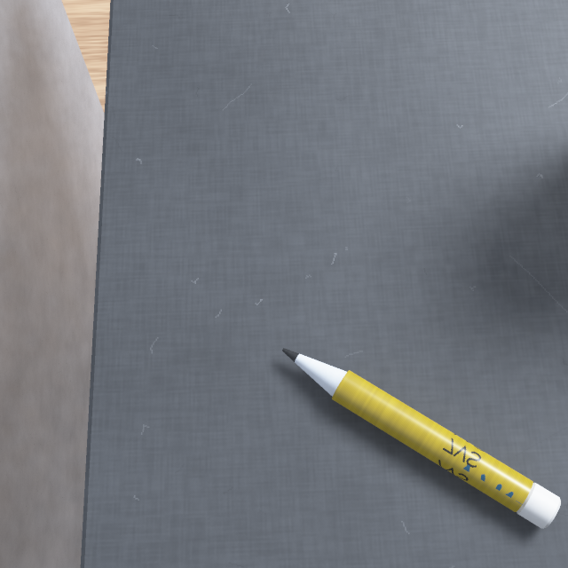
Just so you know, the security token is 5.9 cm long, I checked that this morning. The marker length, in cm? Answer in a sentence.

The longest visible dimension of the marker is 12 cm.

